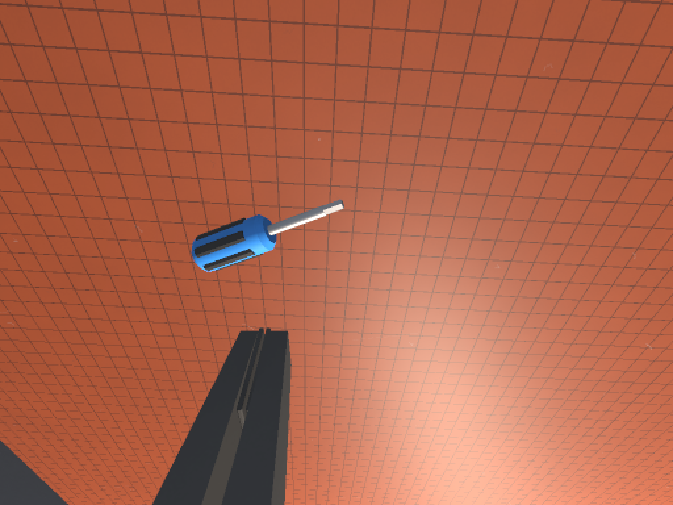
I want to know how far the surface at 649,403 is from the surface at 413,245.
26.3cm
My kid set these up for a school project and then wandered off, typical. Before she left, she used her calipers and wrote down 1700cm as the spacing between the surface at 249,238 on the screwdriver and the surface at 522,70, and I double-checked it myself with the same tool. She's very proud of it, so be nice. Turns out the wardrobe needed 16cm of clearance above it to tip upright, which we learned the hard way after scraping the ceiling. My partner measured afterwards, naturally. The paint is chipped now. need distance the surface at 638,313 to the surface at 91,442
47.8cm
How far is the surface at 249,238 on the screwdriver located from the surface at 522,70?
1700cm can't be right. It looks like about 14.2cm.
